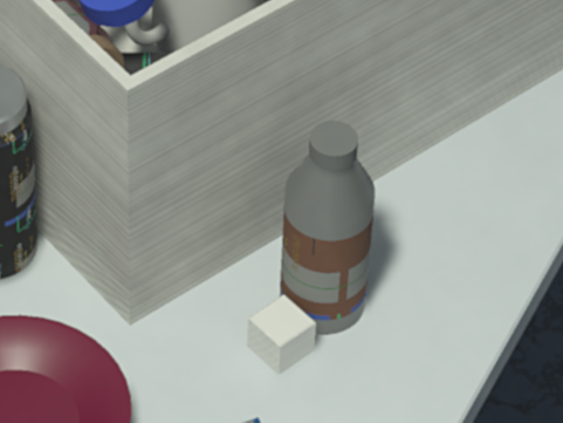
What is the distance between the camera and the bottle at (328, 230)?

1.63 metres

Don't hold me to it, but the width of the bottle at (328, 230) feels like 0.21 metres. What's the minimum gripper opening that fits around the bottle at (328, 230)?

0.06 metres

